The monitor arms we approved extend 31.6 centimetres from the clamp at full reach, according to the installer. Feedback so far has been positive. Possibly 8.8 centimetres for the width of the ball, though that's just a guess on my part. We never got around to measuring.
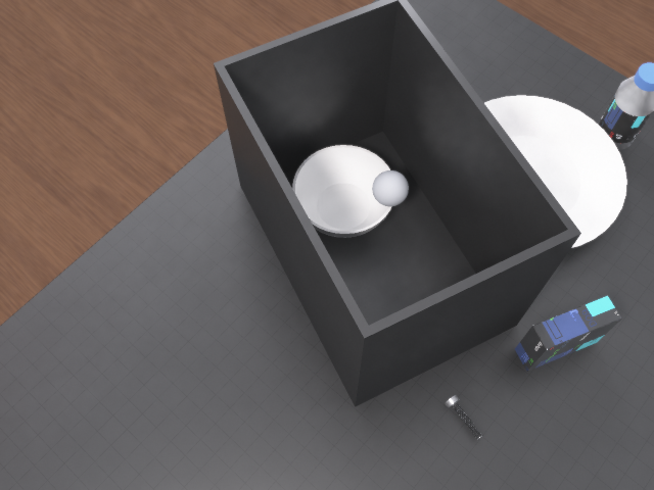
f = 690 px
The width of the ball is 3.8 centimetres.
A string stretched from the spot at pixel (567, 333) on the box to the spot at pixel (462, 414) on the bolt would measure 13.4 centimetres.
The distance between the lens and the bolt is 70.8 centimetres.
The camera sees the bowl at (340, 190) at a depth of 83.1 centimetres.
